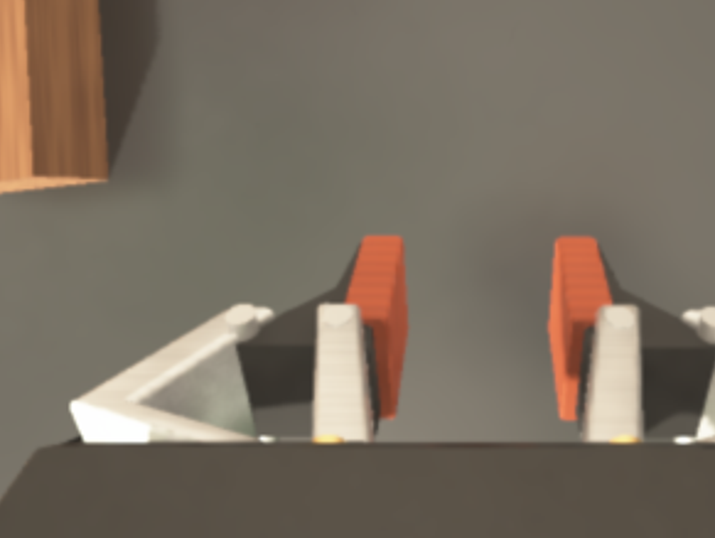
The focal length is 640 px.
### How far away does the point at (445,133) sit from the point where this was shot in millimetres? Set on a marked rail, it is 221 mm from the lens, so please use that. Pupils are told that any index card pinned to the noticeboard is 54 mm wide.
221 mm

